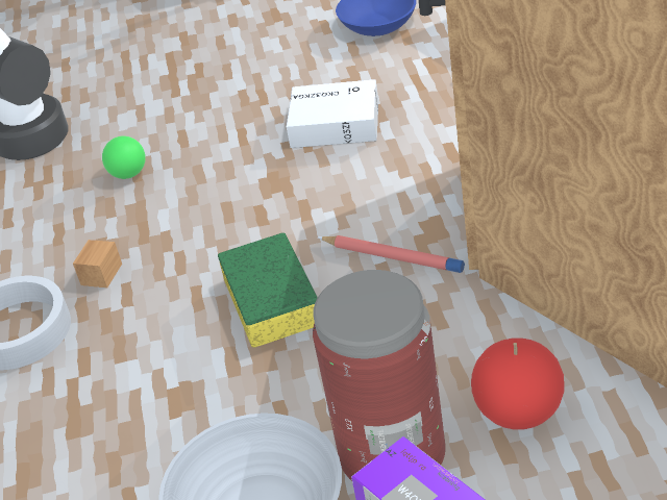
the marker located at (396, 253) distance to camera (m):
1.016
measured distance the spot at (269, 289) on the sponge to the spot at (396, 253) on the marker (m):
0.121
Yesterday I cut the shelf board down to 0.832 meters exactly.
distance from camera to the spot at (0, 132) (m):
1.211
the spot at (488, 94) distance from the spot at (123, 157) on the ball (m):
0.435
